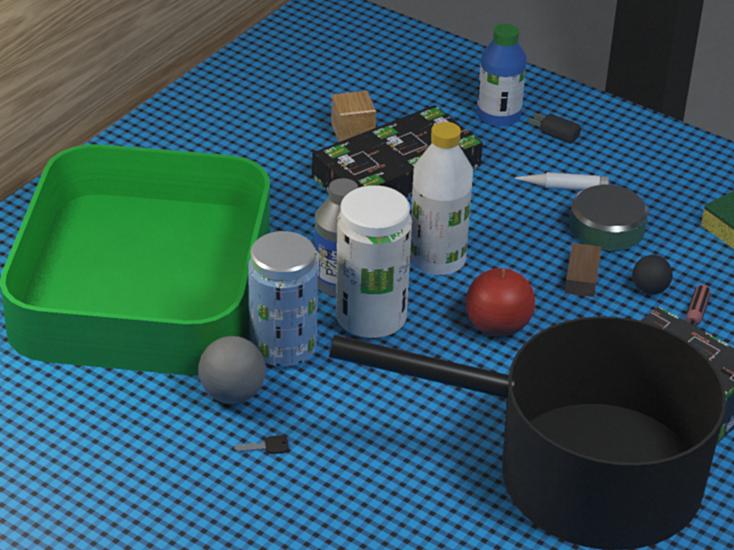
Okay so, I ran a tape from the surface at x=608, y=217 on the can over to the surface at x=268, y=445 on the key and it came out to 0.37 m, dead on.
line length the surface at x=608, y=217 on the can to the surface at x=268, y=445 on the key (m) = 0.37
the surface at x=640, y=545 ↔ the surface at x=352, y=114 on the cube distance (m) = 0.52
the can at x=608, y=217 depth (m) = 1.5
